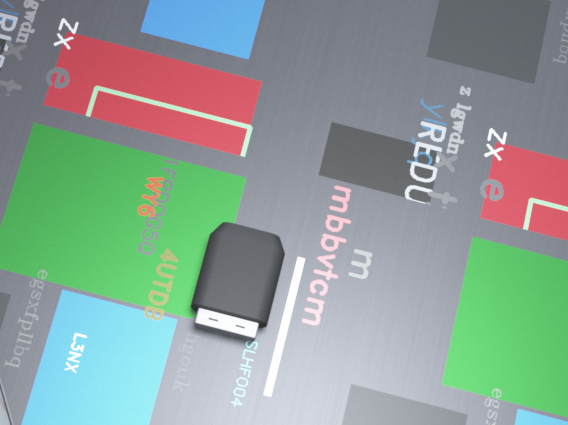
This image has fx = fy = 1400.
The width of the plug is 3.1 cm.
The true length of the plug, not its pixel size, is 4.4 cm.
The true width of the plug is 3.1 cm.
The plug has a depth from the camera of 55.2 cm.
